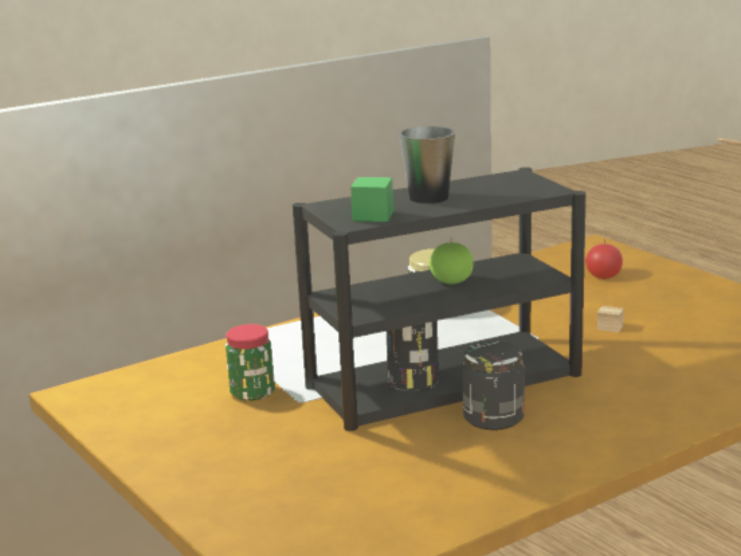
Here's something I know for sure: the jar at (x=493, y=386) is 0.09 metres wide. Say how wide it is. 0.09 metres.
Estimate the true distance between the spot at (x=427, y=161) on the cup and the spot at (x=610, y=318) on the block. 0.53 metres.
